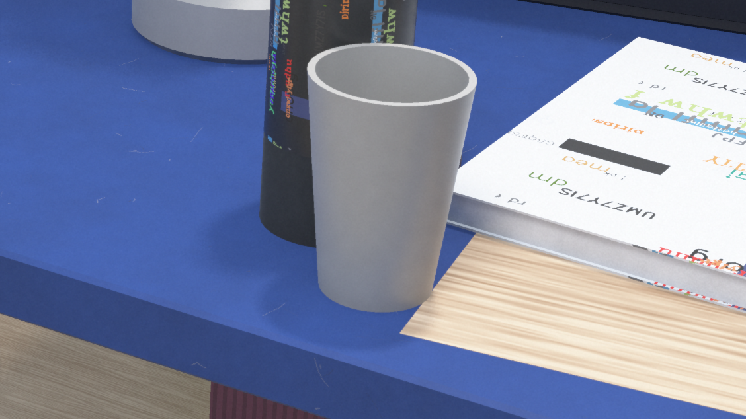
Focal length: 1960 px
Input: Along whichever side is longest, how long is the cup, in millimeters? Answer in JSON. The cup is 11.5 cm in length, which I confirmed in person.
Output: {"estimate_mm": 115}
